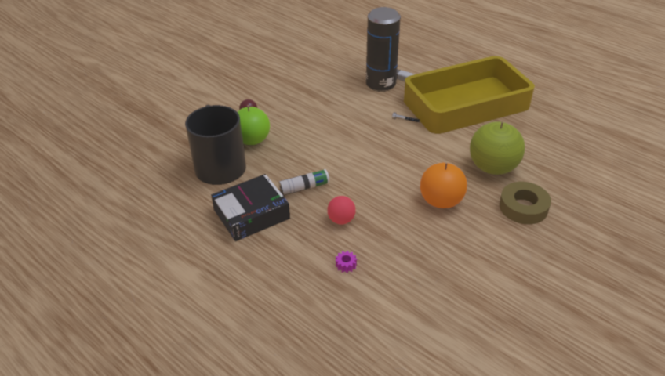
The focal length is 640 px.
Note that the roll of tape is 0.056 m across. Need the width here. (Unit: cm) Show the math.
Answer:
Physical size = 5.6 cm (as stated)
Answer: 5.6 cm
